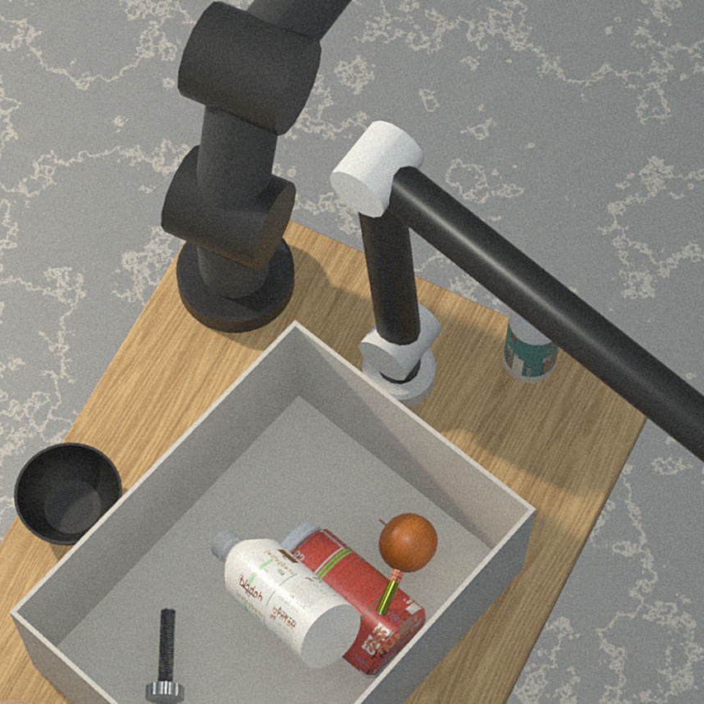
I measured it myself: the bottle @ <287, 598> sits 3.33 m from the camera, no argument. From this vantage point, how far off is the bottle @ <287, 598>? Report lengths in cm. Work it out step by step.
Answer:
Distance ≈ 333.0 cm, as given
There's nothing to calculate: the depth is 333.0 cm.
